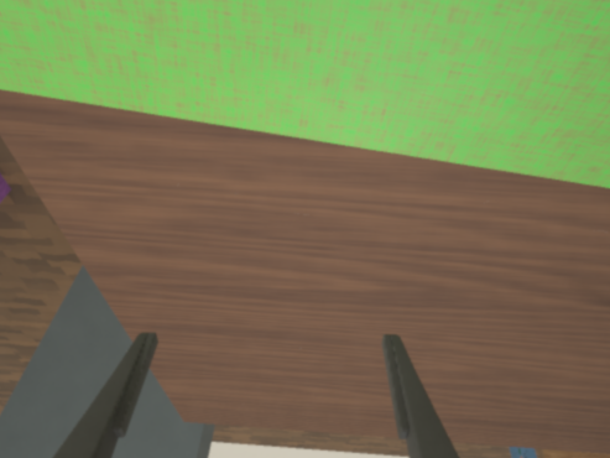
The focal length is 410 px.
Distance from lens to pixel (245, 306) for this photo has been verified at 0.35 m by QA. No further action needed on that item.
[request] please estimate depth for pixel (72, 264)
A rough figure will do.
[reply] About 1.59 m.
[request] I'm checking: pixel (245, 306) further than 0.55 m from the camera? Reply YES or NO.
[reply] NO.
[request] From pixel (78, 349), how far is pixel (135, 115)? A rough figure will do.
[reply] About 1.09 m.
